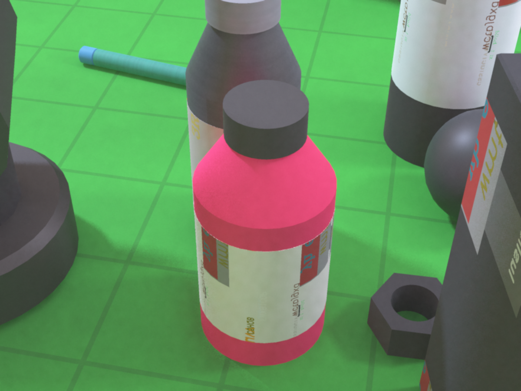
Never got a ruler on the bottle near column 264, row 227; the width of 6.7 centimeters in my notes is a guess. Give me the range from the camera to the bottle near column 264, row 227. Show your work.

Physical size ≈ 5.2 cm
Endpoints: (195, 226), (333, 219)
Apparent size = √((333 − 195)² + (226 − 219)²) = 138 px
Focal length ≈ 790 px
Distance = focal length × physical size / apparent size = 790 × 5.2 / 138 = 29.8 cm
